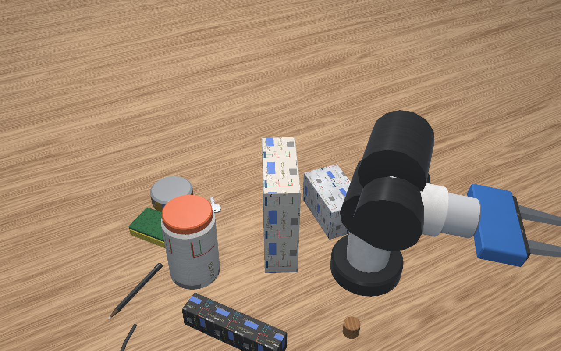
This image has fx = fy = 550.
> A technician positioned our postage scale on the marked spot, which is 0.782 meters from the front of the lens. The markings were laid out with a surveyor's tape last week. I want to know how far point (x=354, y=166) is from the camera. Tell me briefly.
Around 1.217 meters.
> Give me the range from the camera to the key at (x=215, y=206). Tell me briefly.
Depth: 1.109 meters.
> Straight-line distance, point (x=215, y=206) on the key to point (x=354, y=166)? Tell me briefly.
Straight line: 0.327 meters.
